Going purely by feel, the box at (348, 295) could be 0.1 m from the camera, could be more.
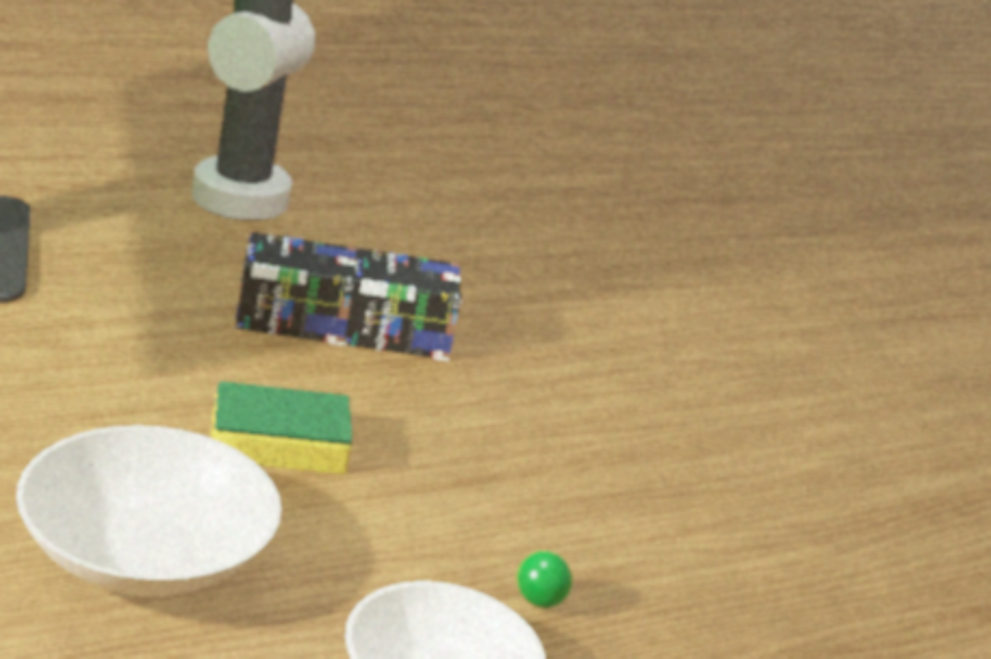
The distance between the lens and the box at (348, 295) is 1.387 m.
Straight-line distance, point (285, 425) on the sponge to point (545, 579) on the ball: 0.244 m.
